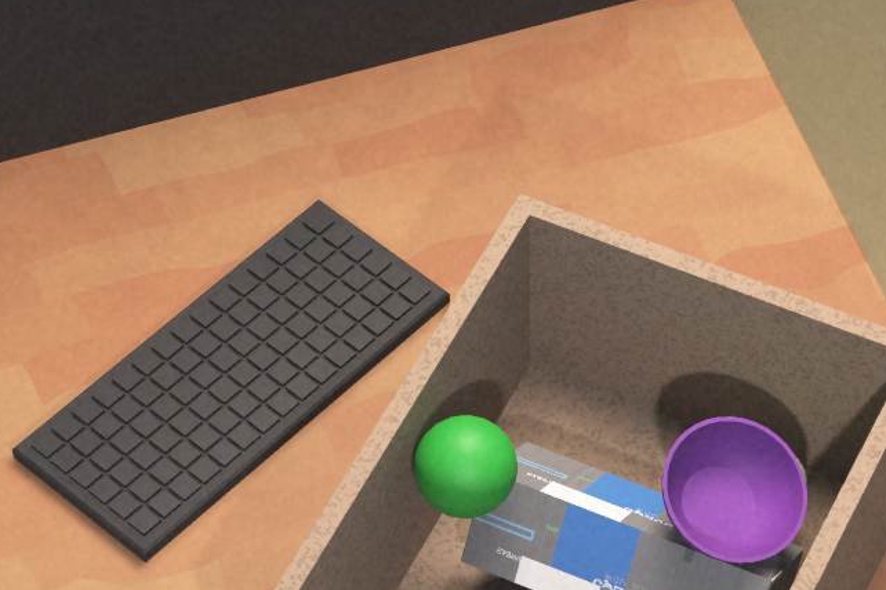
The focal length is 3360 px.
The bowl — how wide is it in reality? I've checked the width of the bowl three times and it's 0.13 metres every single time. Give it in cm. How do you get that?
Physical size ≈ 13.0 cm (given)
So the width is 13.0 cm.
